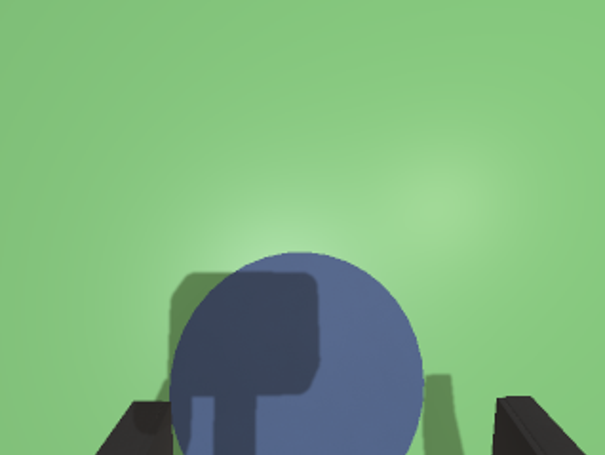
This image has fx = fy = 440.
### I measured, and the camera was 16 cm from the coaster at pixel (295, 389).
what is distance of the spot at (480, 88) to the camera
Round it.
The range from the camera to the spot at (480, 88) is 19 cm.

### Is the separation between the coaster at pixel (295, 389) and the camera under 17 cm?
yes

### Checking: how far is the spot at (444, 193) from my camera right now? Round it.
The range from the camera to the spot at (444, 193) is 18 cm.

